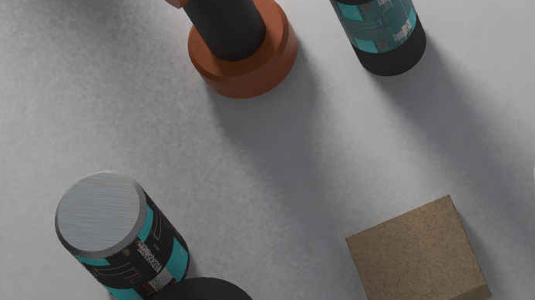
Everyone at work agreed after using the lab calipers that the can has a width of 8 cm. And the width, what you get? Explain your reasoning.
Physical size: about 8.0 cm (your figure)
So the width is 8.0 cm.
